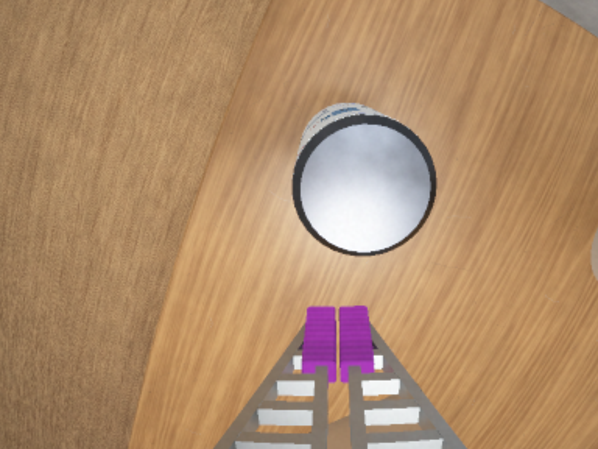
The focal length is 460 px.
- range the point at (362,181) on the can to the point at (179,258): 19.4cm
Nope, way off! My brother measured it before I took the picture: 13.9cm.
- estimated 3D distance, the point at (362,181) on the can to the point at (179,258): 13.9cm
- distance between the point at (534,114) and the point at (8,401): 138.4cm
